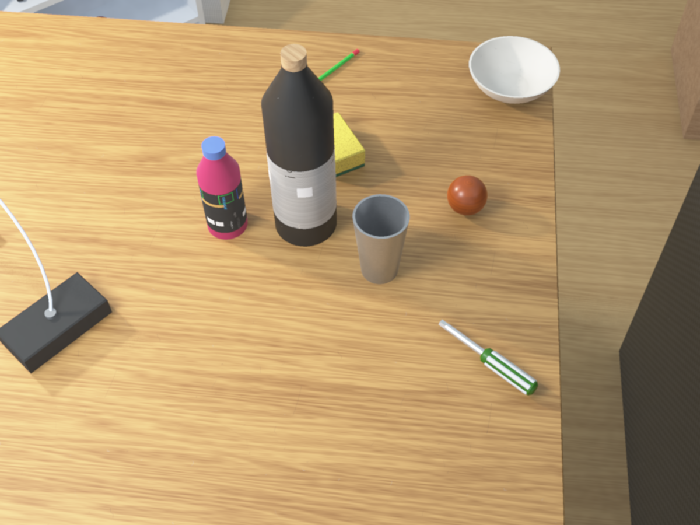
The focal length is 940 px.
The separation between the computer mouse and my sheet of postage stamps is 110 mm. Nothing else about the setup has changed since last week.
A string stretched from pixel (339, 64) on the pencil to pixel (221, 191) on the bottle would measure 393 mm.
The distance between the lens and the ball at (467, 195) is 1288 mm.
